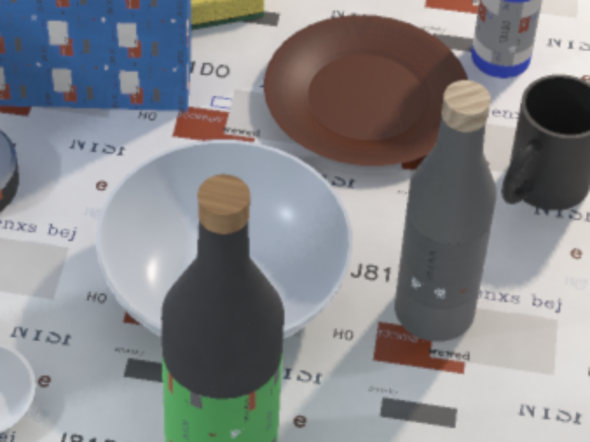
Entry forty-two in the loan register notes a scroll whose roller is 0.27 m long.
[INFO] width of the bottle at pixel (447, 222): 0.06 m
